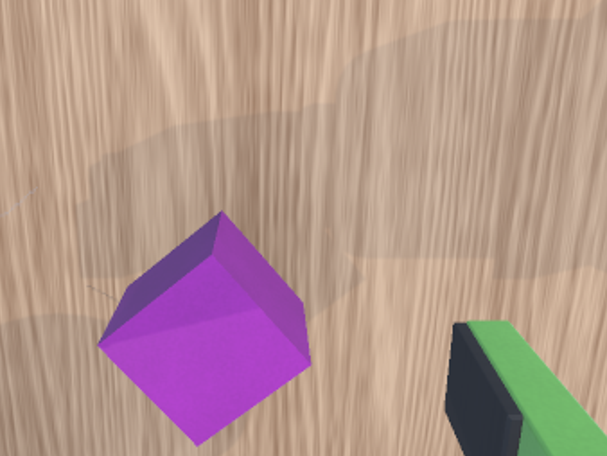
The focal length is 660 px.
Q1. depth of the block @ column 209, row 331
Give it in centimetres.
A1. 12.5 cm, roughly.

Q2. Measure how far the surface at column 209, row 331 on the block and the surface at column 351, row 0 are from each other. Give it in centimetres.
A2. Somewhere around 7.3 cm.

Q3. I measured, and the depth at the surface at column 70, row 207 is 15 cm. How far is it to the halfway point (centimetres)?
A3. Going by the figure you gave, it's 7.5 cm.

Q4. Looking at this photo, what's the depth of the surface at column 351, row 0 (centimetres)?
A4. It's 14 cm away.

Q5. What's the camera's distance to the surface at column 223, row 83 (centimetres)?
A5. 14.4 cm.

